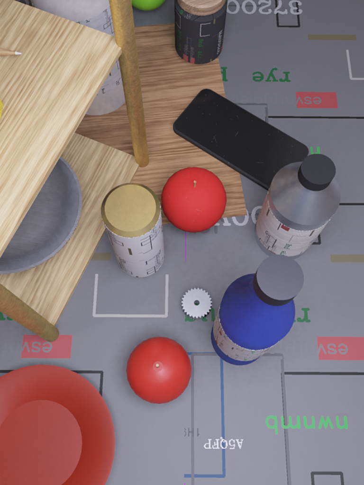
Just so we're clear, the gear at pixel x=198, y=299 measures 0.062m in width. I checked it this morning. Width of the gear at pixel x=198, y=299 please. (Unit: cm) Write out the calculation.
True size ≈ 6.2 cm (as stated)
So the width is 6.2 cm.
